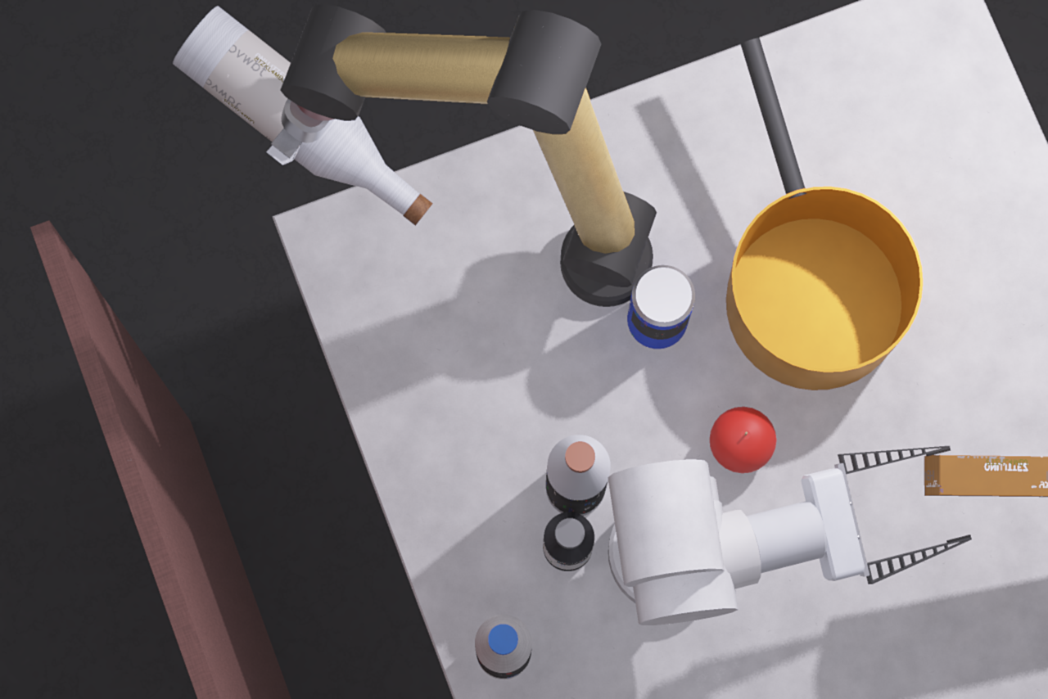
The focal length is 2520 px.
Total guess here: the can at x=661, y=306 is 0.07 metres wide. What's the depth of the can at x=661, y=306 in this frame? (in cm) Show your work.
Real span ≈ 6.4 cm
Opposite edges: (630, 299), (690, 314)
Apparent span = √((690 - 630)² + (314 - 299)²) = 62 px
Depth = focal length × real span / apparent span = 2520 × 6.4 / 62 = 260.1 cm
